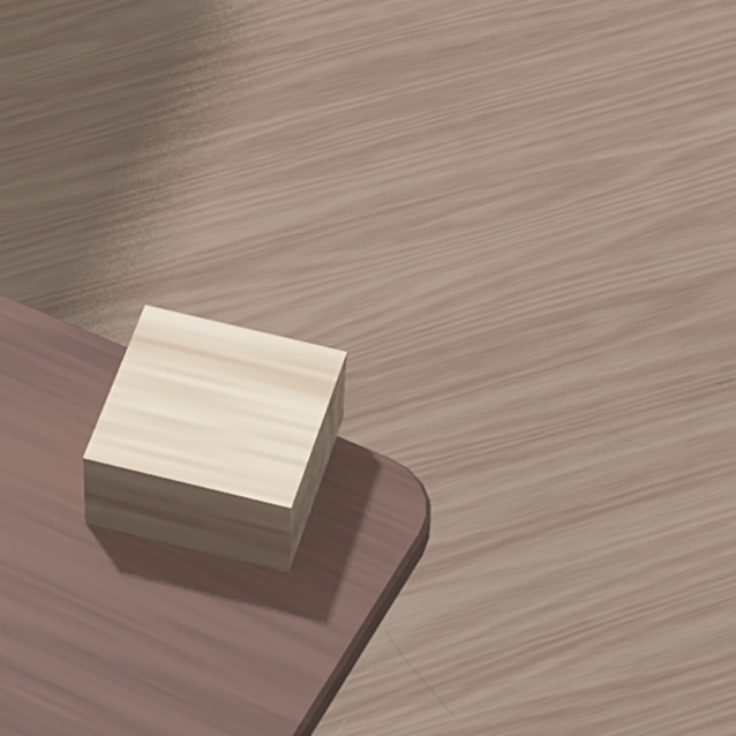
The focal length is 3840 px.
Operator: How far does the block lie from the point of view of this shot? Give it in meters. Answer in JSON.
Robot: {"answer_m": 0.711}
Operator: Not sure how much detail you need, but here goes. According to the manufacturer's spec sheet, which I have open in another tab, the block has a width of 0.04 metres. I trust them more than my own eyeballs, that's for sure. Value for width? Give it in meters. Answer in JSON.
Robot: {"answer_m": 0.04}
